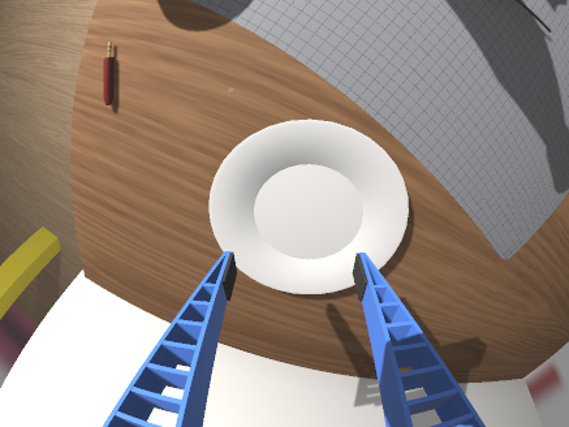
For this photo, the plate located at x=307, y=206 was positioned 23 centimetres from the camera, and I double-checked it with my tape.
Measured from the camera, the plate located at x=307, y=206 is 23 centimetres away.
